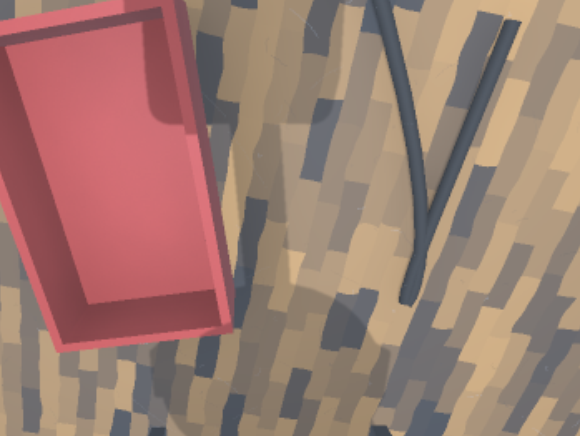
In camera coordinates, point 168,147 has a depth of 7 inches.
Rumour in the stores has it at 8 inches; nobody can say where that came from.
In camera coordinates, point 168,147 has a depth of 7 inches.
